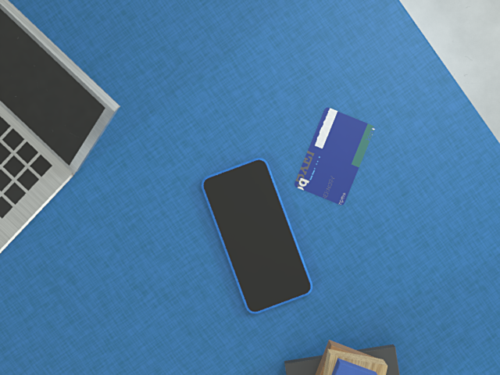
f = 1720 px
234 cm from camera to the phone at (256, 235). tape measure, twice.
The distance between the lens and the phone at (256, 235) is 234 cm.
